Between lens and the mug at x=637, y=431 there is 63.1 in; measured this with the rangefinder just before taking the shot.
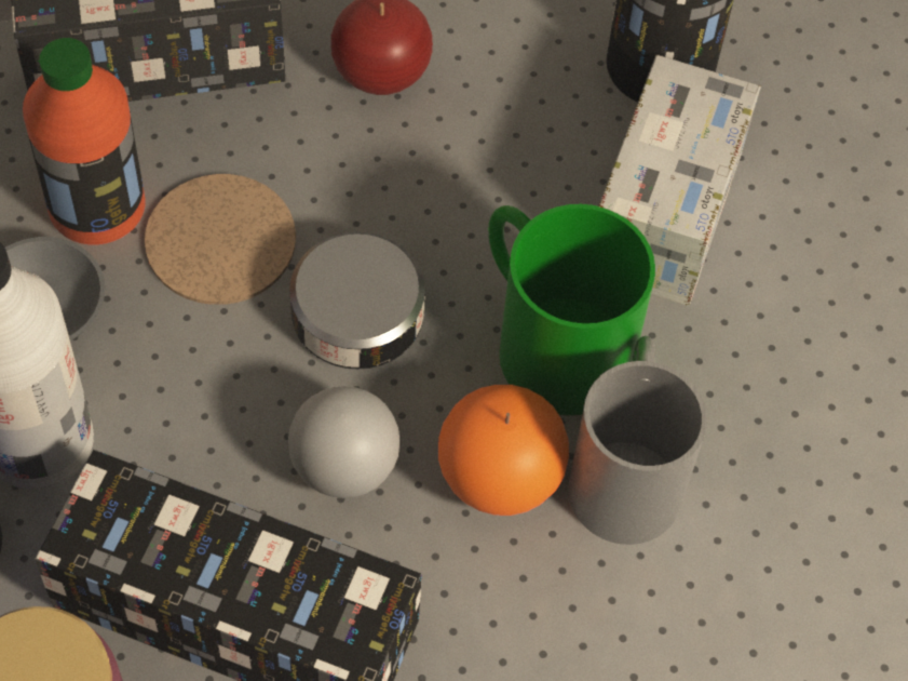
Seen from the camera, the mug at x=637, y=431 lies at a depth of 63.1 in.
